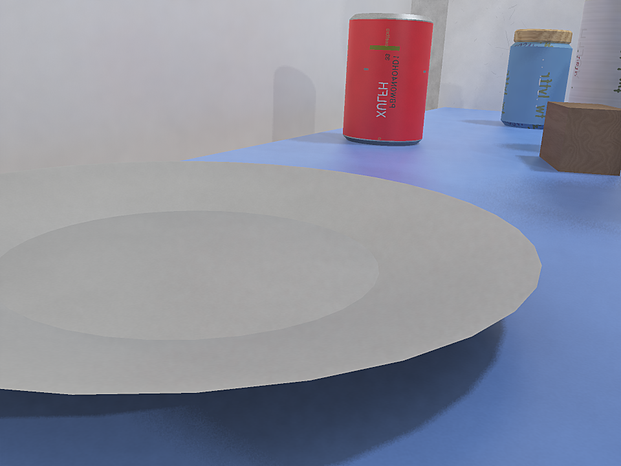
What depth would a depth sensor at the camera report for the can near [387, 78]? 50 cm
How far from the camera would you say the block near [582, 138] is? 42 cm
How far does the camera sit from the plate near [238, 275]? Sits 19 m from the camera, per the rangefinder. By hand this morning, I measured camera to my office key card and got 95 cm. 19 m can't be right. It looks like about 19 cm.
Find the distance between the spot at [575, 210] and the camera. 31 cm
